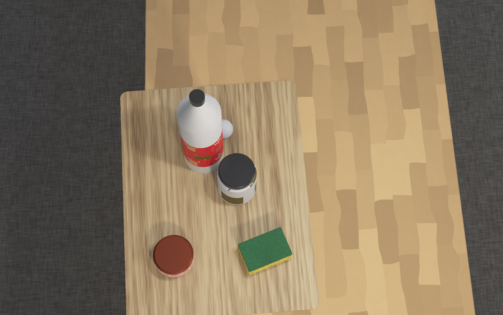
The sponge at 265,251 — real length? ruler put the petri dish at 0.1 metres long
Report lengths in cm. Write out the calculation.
Distance: about 174.4 cm
Opposite edges: (242, 259), (286, 241)
Size in pixels = sqrt((286 - 242)^2 + (259 - 241)^2) = 48 px
Focal length: about 830 px
Real size = distance * size in pixels / focal length = 174.4 * 48 / 830 = 10.1 cm
